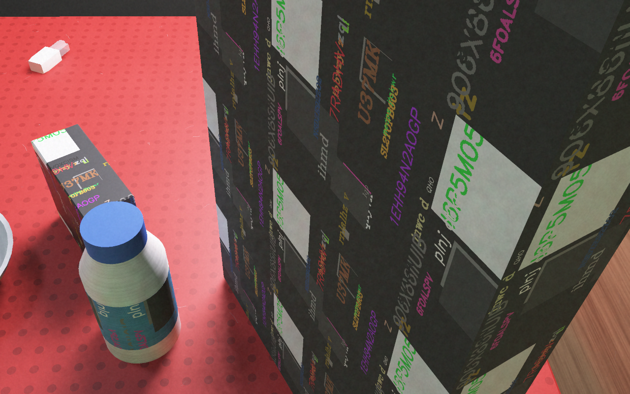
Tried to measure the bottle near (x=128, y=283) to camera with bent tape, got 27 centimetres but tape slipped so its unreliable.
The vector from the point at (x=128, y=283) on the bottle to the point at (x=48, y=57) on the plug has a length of 33 centimetres.
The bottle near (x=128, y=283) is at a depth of 30 centimetres.
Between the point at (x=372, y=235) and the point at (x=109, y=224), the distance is 16 centimetres.
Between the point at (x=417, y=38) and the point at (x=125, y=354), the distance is 28 centimetres.
